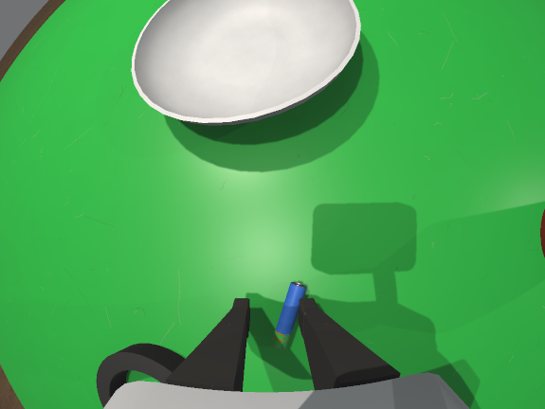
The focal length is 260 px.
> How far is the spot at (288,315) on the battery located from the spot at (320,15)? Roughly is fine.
23 cm.
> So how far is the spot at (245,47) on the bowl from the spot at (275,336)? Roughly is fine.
22 cm.
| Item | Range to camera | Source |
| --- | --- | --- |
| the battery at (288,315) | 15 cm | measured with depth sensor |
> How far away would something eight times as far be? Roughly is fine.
120 cm.
